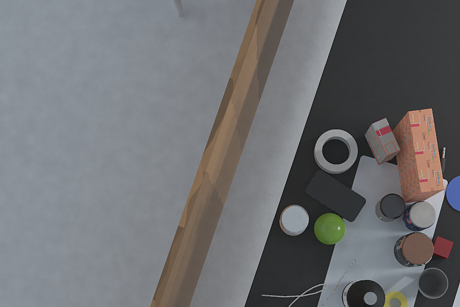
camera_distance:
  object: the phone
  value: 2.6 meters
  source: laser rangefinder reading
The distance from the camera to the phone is 2.6 meters.
